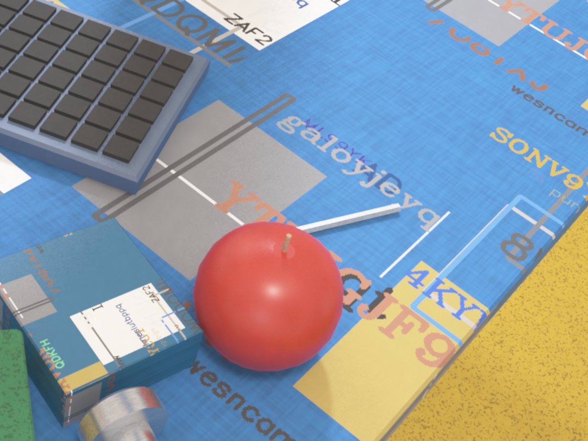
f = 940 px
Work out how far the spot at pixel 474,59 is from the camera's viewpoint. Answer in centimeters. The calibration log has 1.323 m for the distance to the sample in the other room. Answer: 71.7cm
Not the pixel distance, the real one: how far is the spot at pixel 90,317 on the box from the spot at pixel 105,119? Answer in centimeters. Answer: 15.5cm
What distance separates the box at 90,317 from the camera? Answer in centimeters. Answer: 43.4cm
